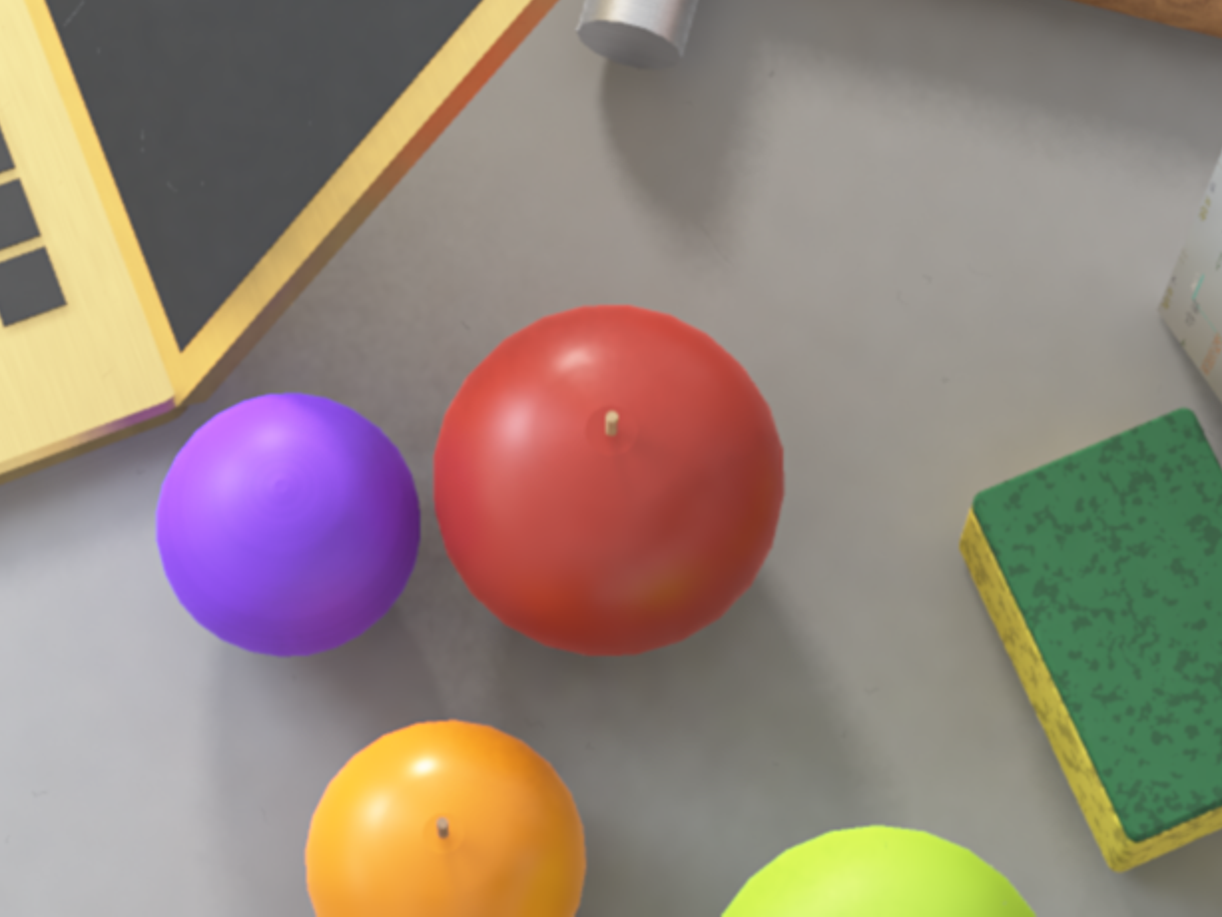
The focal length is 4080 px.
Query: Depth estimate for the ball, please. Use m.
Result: Approximately 0.915 m.
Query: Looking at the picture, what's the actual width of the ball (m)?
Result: Maybe 0.059 m.
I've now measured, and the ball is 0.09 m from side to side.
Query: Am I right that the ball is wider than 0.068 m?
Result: Yes.
